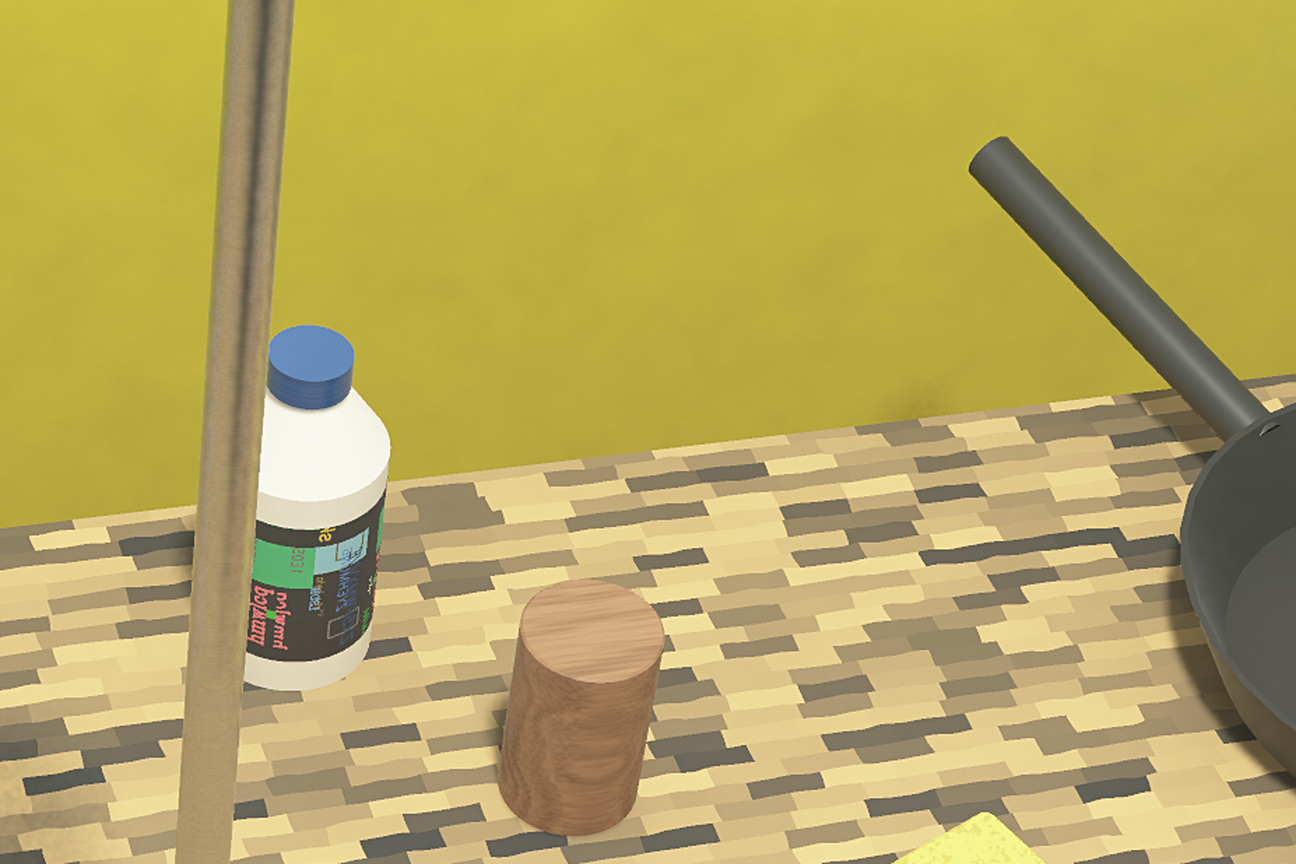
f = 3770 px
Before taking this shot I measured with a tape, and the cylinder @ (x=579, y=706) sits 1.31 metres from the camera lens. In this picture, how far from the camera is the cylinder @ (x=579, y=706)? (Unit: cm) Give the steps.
Distance from the camera = 131.0 cm (your figure)
Answer: 131.0 cm
